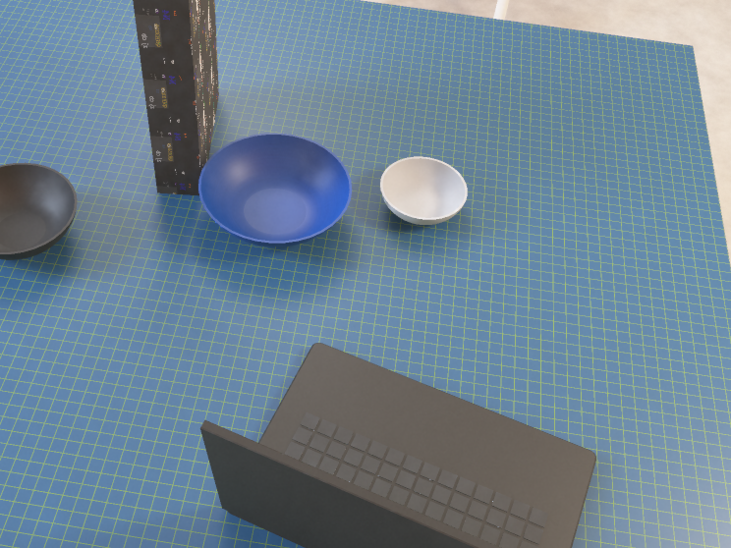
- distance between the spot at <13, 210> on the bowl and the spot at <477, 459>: 63 cm
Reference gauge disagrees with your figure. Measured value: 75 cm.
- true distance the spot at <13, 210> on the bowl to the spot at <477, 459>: 75 cm
